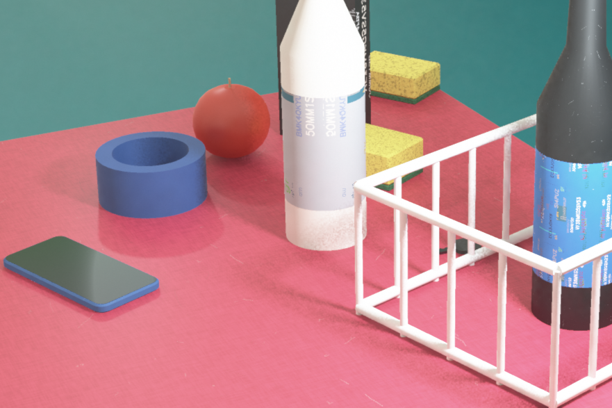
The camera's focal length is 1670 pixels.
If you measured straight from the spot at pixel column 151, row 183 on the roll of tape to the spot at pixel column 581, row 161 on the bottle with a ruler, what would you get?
1.5 feet
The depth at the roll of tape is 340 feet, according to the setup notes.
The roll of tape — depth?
340 feet can't be right. It looks like about 5.2 feet.
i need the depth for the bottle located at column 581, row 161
4.4 feet
